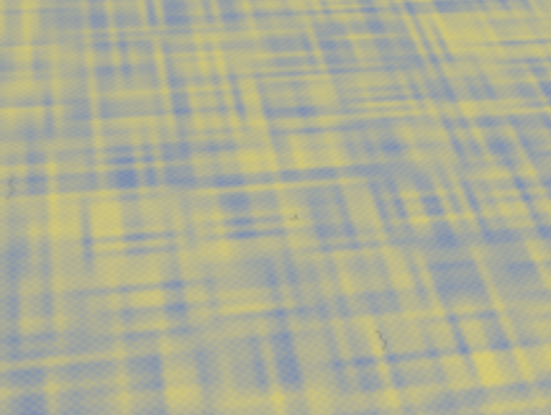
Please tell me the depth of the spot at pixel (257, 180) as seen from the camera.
27 cm
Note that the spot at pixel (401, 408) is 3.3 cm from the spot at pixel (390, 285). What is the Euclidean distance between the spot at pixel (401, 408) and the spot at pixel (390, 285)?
3.3 cm
